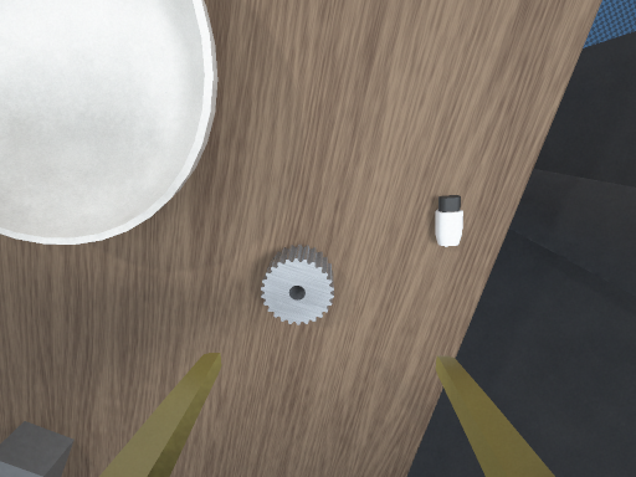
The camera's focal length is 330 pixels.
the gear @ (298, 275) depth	0.174 meters
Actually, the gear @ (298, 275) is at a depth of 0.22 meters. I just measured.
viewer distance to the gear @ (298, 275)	0.22 meters
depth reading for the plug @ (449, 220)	0.222 meters
